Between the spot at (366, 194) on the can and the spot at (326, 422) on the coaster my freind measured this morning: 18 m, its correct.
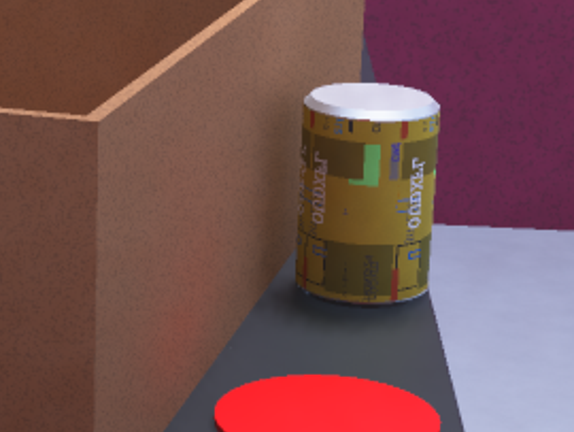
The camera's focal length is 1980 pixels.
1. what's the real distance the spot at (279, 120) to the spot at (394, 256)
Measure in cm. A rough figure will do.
10 centimeters
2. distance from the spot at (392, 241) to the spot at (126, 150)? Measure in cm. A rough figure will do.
30 centimeters
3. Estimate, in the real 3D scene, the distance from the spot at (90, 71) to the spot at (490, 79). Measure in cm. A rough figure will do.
252 centimeters
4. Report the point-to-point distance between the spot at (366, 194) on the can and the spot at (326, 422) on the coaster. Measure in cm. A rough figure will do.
It looks closer to 18 centimeters, so I'd double-check that 18 m.
